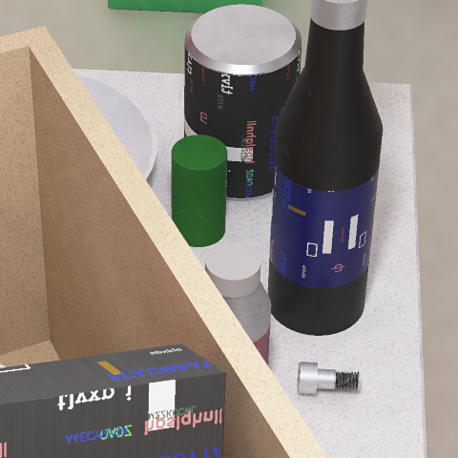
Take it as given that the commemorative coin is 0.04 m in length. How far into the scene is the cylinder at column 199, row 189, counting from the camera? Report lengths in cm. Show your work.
Real span ≈ 7.2 cm
Edge pixels: (199, 135), (199, 246)
Span in the image = 246 - 135 = 111 px
Focal length ≈ 1690 px
Distance = focal length × real span / span in the image = 1690 × 7.2 / 111 = 109.6 cm
